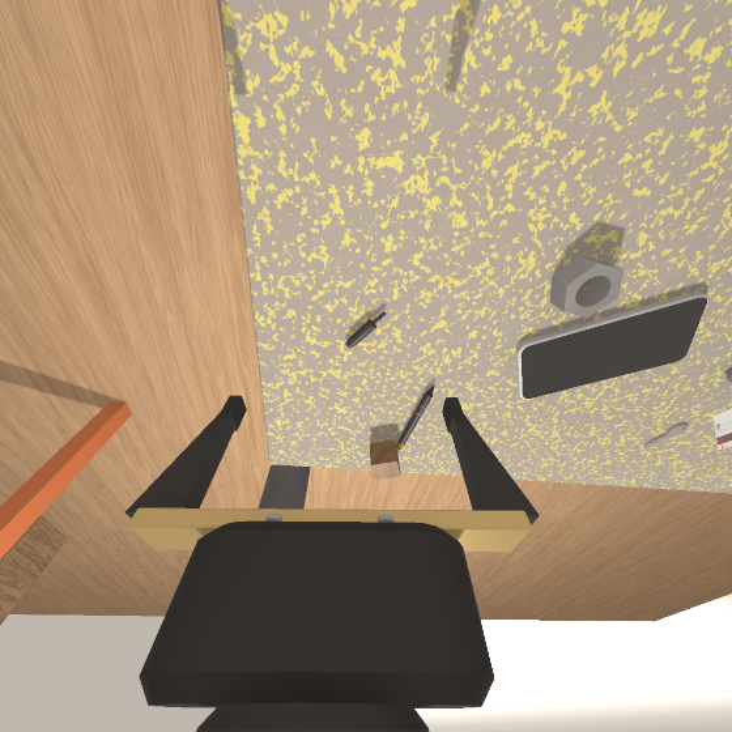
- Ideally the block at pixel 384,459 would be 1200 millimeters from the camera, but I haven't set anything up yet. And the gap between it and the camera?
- 316 millimeters
